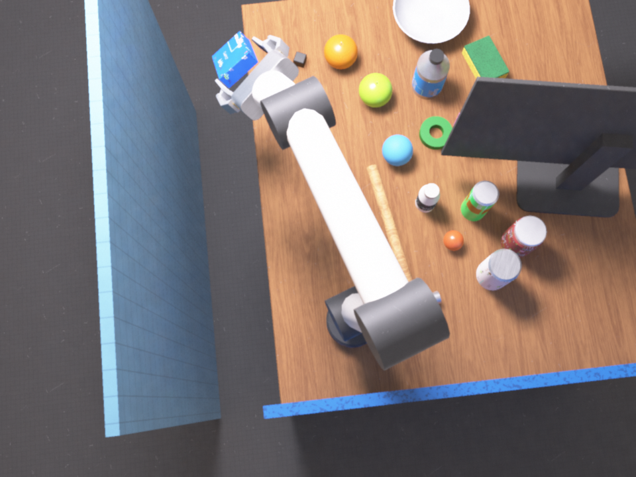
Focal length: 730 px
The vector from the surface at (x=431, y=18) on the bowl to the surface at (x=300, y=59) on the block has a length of 12.6 inches.
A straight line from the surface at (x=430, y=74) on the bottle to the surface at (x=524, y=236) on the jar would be 15.3 inches long.
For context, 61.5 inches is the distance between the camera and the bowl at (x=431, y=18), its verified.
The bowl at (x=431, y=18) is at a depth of 61.5 inches.
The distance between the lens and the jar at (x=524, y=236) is 53.1 inches.
